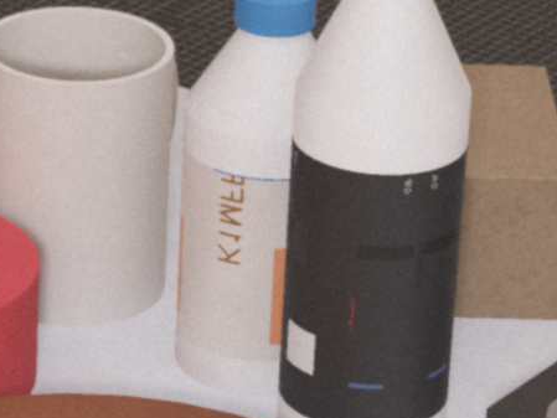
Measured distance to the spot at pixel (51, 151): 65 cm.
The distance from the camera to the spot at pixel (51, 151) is 65 cm.
